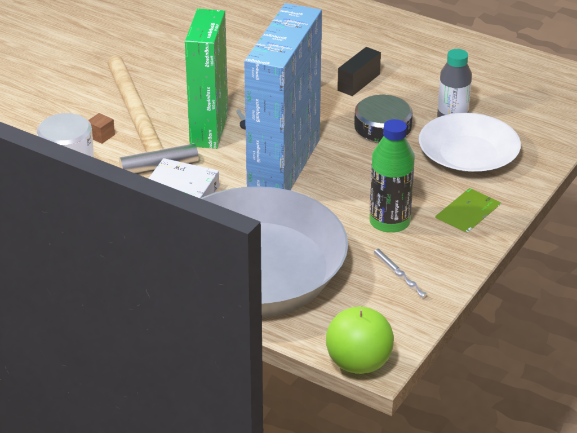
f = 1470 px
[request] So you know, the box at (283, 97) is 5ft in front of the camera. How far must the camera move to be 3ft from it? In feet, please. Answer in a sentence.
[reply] It works out to 2ft.
